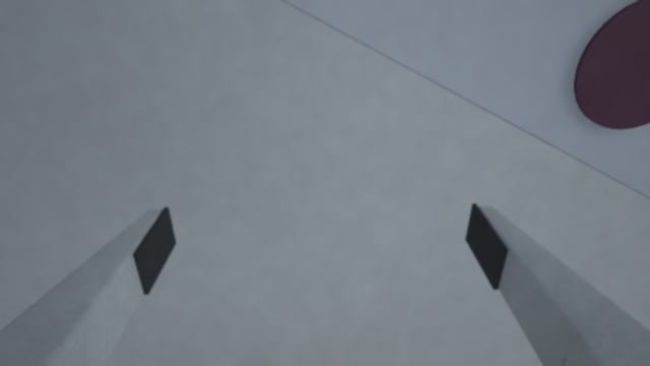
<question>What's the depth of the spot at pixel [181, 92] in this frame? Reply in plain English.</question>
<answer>The spot at pixel [181, 92] sits 0.93 m from the camera.</answer>
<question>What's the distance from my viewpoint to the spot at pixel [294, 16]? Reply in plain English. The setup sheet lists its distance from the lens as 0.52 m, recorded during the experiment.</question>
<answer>The distance from the camera to the spot at pixel [294, 16] is 0.52 m.</answer>
